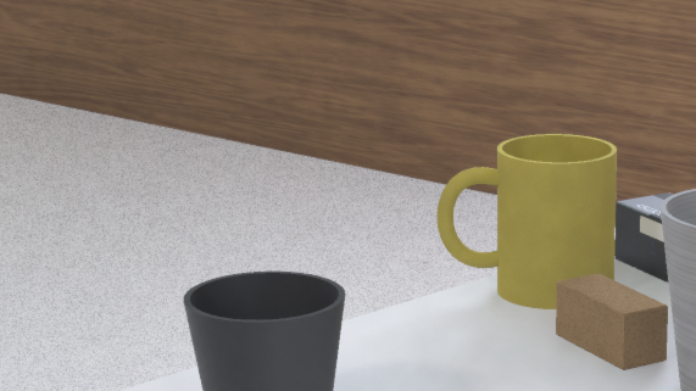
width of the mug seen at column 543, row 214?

The width across the mug seen at column 543, row 214 works out to 10.6 centimetres.

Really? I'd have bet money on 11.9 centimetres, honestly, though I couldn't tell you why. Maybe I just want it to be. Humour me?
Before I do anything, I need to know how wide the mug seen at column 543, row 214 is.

The physical width of the mug seen at column 543, row 214 comes out to 10.6 centimetres.

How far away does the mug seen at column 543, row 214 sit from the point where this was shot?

Along the camera's viewing axis, the mug seen at column 543, row 214 is 113.4 centimetres out.

